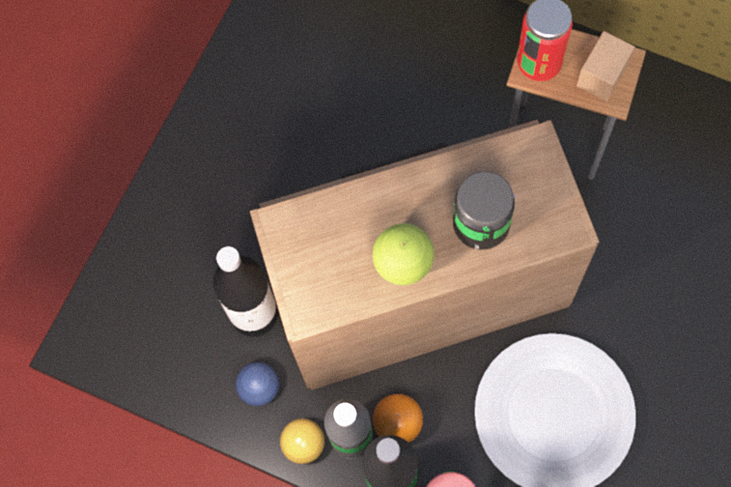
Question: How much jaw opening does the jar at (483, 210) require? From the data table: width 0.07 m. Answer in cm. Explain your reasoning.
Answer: Real size = 7.0 cm (given)
So the width is 7.0 cm.
